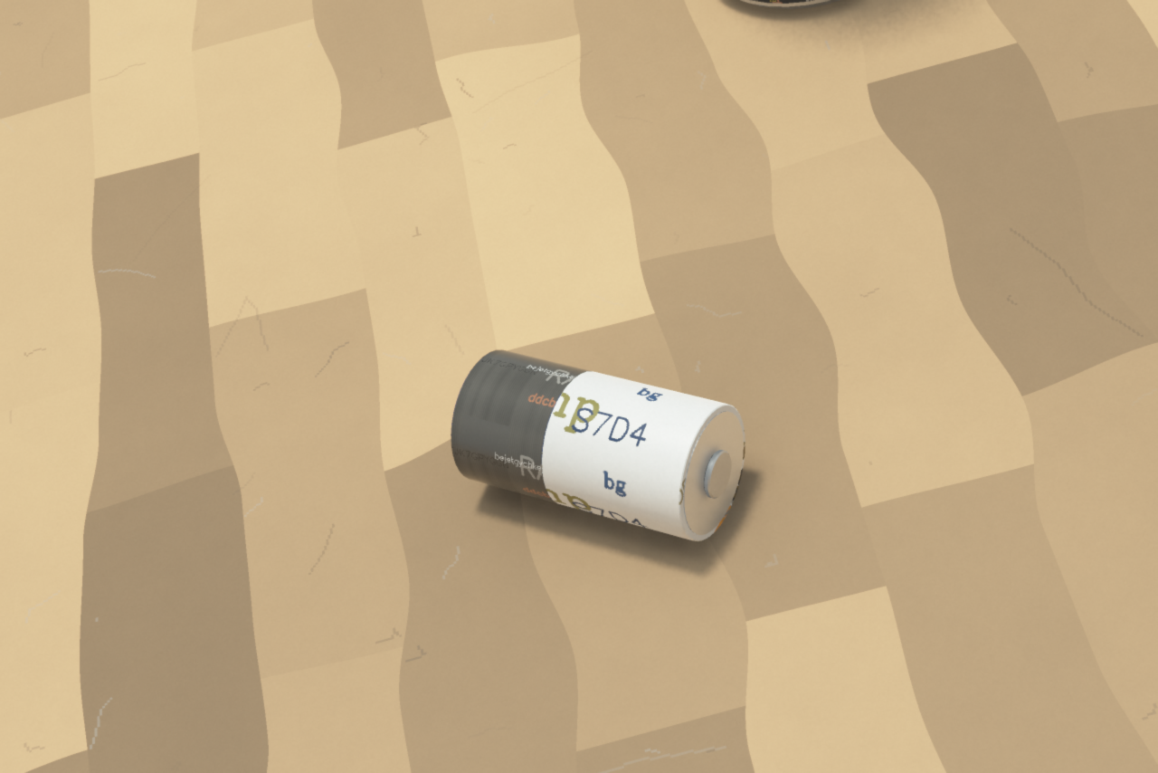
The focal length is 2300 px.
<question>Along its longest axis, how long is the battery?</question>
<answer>~5.5 cm</answer>
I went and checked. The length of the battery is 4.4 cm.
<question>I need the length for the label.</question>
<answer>4.4 cm</answer>
